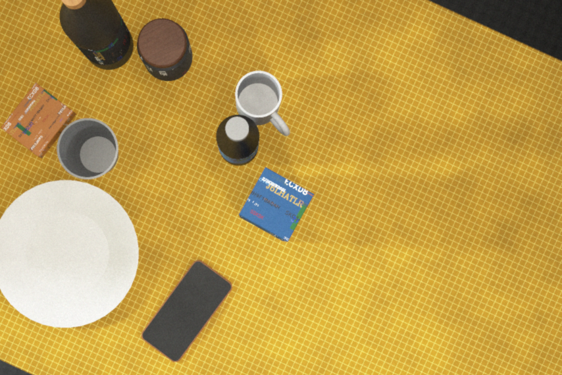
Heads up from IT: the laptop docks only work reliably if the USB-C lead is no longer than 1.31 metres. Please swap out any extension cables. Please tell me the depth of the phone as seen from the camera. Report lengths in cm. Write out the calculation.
True span ≈ 7.0 cm
Edge pixels: (168, 297), (205, 325)
Span in the image = √((205 - 168)² + (325 - 297)²) = 46 px
Focal length ≈ 930 px
Depth = focal length · true span / span in the image = 930 · 7.0 / 46 = 141.5 cm
